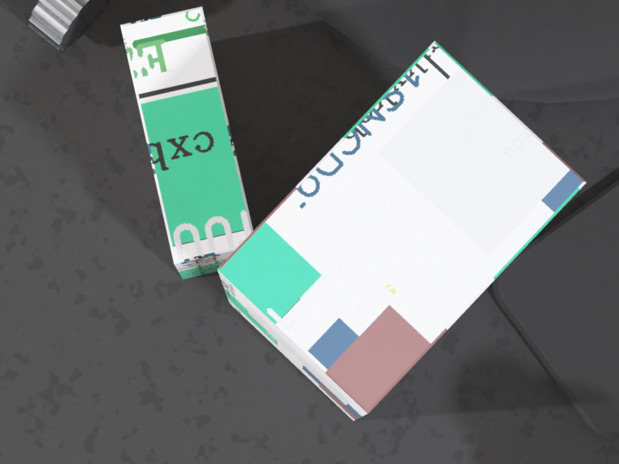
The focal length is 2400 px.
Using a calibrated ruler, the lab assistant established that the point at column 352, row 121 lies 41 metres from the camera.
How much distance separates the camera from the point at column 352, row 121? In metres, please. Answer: Roughly 0.882 metres. The 41 metres figure must have the wrong number or unit.
